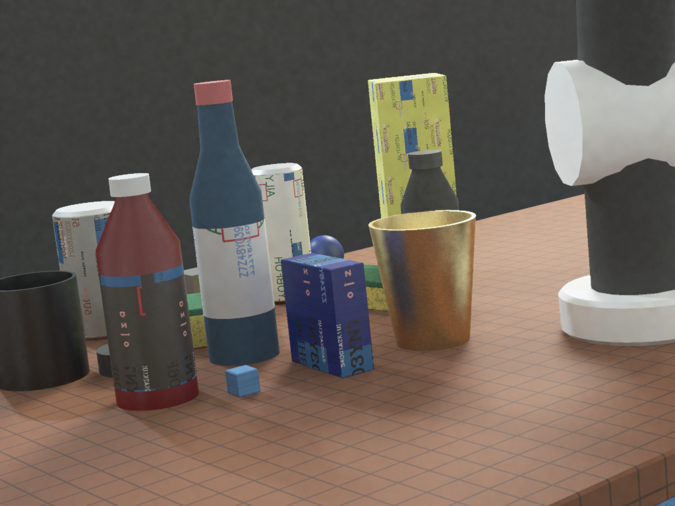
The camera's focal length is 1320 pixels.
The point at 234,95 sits 1805 mm from the camera.
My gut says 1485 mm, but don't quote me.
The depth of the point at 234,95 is 1805 mm.
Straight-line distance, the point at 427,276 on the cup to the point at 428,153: 146 mm.
